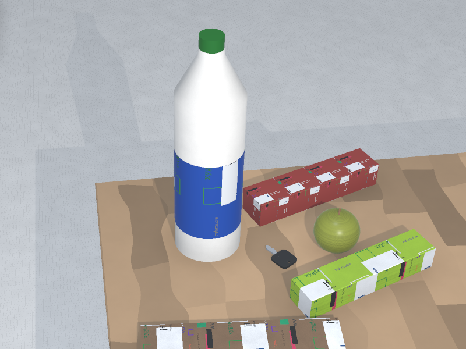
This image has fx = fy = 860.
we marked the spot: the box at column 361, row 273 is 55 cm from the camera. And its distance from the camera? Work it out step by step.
Distance ≈ 55.0 cm (as stated)
So the depth is 55.0 cm.
